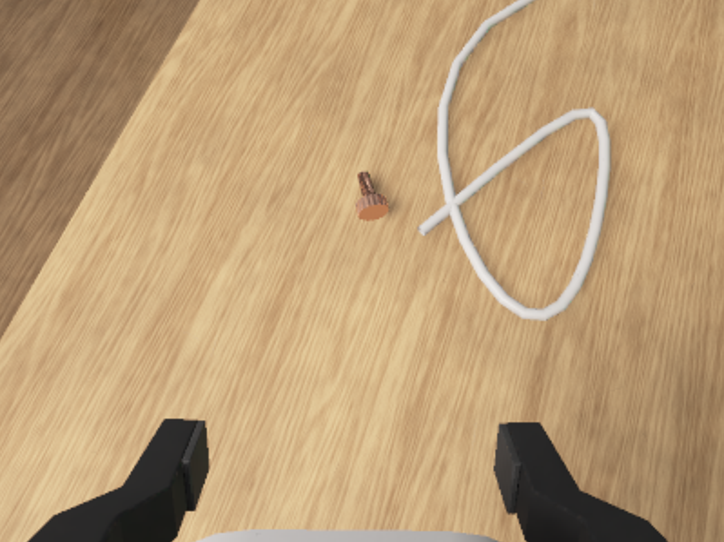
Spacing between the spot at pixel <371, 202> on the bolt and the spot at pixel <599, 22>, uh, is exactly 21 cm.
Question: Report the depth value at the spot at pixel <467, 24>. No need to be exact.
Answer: It's 42 cm away.

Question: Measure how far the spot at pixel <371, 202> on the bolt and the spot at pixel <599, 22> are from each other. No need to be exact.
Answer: It comes to 21 cm.

